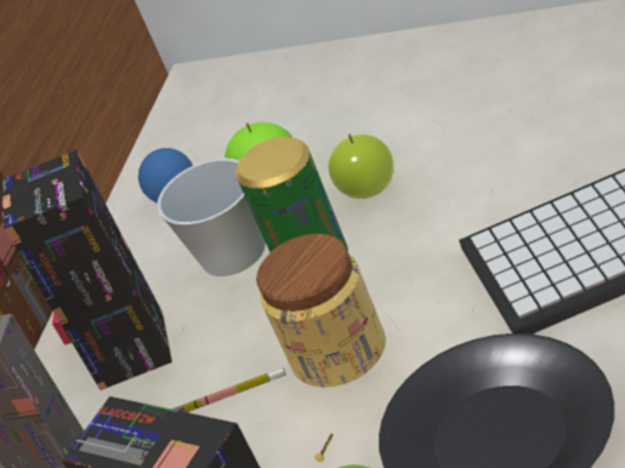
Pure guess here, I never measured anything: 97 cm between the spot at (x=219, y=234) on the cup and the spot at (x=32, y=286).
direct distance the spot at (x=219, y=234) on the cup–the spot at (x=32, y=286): 69.3 cm
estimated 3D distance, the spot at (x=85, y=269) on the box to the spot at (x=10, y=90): 245.4 cm
